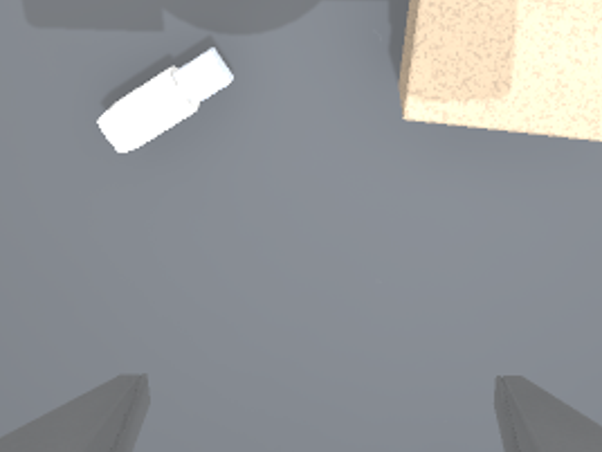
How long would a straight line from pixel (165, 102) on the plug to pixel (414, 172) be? 0.089 metres
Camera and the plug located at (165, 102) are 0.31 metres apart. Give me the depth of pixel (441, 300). 0.352 metres
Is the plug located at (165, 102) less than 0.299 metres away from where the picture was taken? nope
